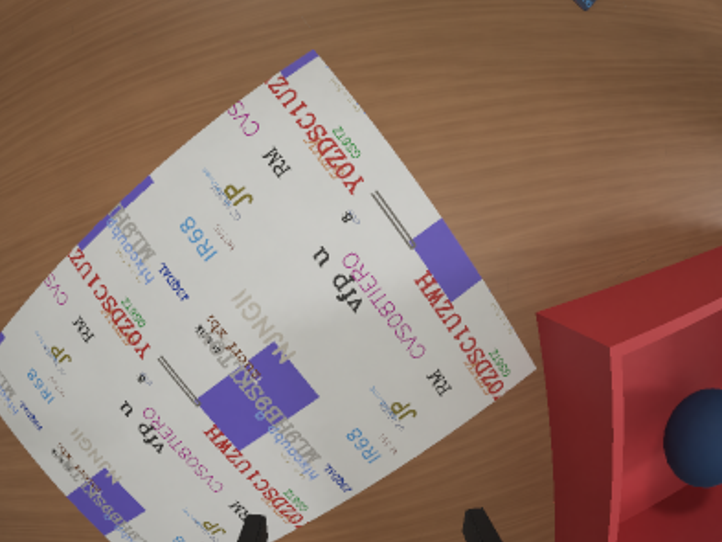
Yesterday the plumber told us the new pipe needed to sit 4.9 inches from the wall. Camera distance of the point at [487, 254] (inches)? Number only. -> 9
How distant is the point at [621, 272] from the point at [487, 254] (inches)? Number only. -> 4
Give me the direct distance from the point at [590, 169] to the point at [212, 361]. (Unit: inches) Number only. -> 9
